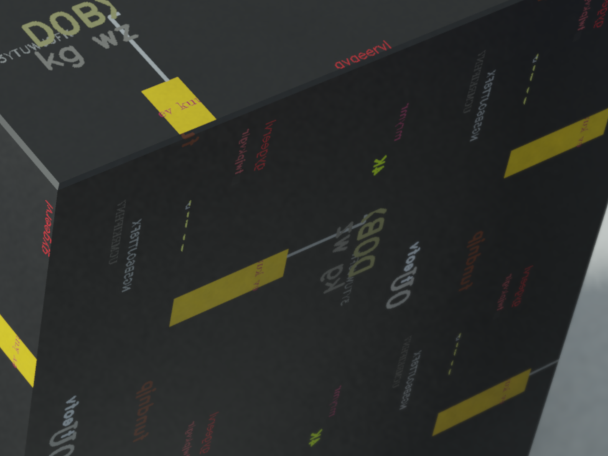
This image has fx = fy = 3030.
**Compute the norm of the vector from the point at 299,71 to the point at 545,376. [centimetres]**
18

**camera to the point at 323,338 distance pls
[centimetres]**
67

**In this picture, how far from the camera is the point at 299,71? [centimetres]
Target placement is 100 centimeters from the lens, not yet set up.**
60

